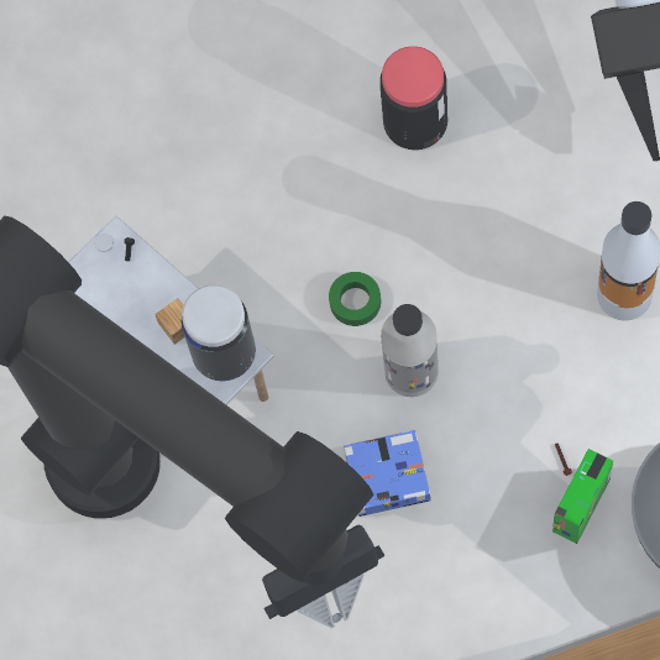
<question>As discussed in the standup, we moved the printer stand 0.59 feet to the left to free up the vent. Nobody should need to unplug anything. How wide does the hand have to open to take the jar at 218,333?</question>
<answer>0.2 feet</answer>
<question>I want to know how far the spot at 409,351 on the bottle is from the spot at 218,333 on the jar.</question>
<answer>0.8 feet</answer>
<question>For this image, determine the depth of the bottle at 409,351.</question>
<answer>8.8 feet</answer>
